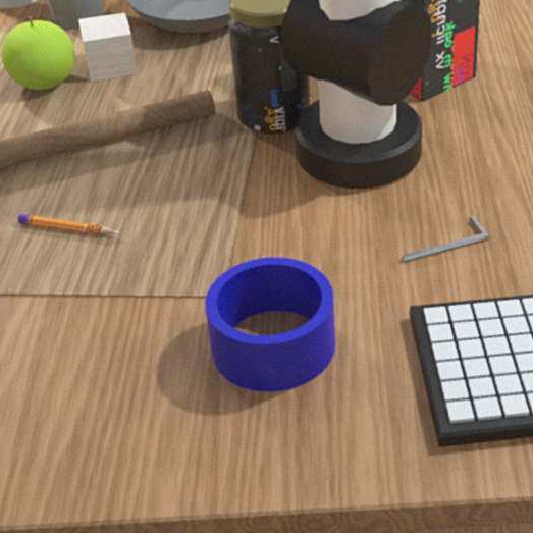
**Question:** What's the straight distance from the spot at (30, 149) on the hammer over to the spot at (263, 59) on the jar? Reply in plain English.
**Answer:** Straight line: 22.7 centimetres.

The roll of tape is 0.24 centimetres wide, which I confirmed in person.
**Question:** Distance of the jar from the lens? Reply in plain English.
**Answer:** Around 98.5 centimetres.

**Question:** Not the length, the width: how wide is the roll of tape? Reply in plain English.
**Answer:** 0.24 centimetres can't be right. It looks like about 8.7 centimetres.

